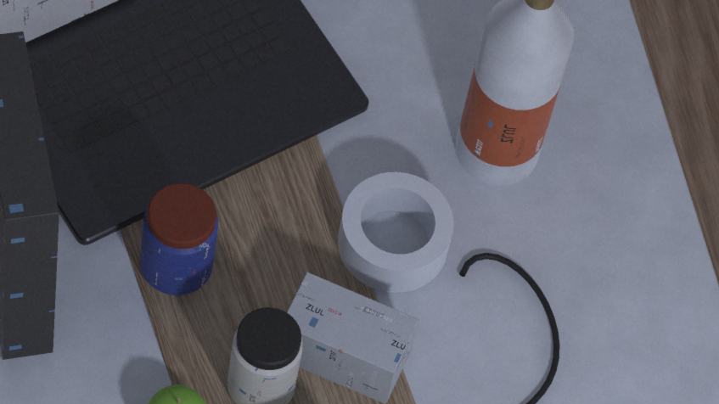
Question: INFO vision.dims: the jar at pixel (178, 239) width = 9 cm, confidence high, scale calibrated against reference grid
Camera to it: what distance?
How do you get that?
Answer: Physical size = 9.0 cm (your figure)
Edge pixels: (142, 235), (215, 243)
Size in the image = √((215 − 142)² + (243 − 235)²) = 73 px
Focal length ≈ 3340 px
Distance from the camera = focal length × physical size ÷ size in the image = 3340 × 9.0 ÷ 73 = 411.8 cm
